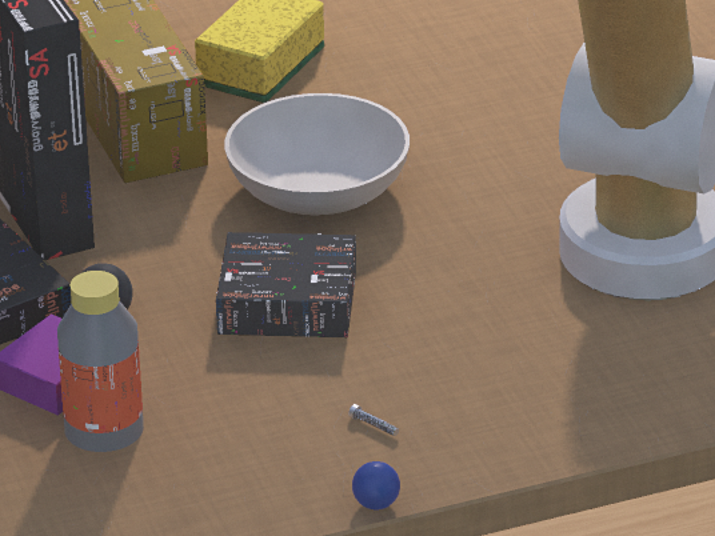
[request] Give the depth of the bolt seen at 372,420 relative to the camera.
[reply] 2.5 metres.
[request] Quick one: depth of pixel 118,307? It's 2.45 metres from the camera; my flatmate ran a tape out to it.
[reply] 2.45 metres.
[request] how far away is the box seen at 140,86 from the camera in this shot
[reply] 2.71 metres.
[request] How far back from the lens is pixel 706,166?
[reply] 2.57 metres.
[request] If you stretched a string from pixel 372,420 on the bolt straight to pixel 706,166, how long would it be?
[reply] 0.28 metres.
